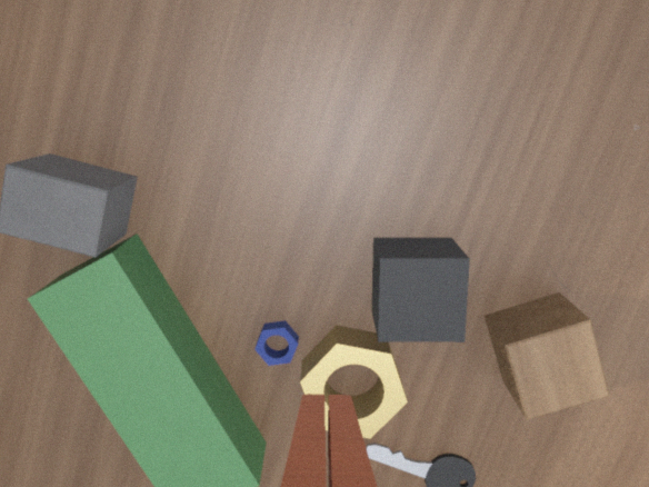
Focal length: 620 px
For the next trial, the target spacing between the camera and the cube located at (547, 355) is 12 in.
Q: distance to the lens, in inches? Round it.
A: 9 in
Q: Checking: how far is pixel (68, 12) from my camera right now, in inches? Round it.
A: 9 in
